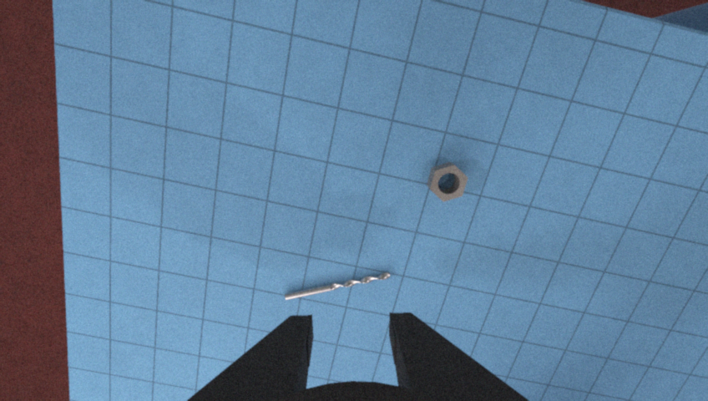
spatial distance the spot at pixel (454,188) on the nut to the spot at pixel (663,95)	4.1 inches
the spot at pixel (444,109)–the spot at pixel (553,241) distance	3.6 inches
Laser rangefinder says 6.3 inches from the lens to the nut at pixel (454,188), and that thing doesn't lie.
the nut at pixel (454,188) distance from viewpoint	6.3 inches
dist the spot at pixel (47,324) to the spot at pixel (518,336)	50.5 inches
